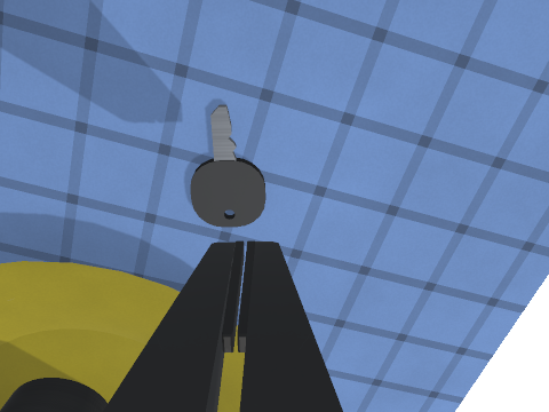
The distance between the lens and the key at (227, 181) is 18 centimeters.
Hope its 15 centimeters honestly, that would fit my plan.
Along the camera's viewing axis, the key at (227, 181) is 18 centimeters out.
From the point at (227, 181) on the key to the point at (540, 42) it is 11 centimeters.
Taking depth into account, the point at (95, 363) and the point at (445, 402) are 16 centimeters apart.
